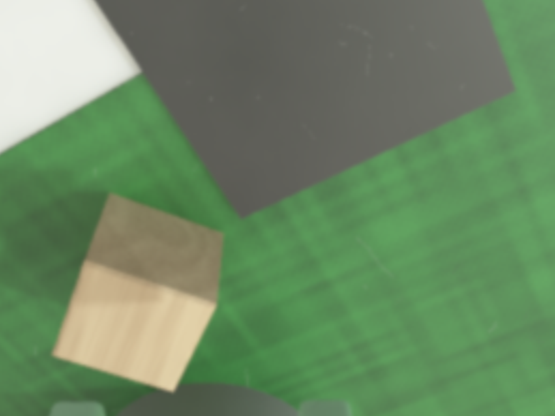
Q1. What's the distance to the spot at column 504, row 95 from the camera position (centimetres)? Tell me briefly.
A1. 16.1 cm.

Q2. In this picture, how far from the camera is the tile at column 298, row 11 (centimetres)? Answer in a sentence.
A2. It's 15.1 cm away.

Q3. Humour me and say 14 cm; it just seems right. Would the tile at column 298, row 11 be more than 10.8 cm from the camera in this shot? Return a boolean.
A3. true

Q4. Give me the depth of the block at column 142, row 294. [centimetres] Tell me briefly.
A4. Somewhere near 15.5 cm.

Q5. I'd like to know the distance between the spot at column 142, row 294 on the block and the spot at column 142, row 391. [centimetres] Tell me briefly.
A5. approx 6.9 cm

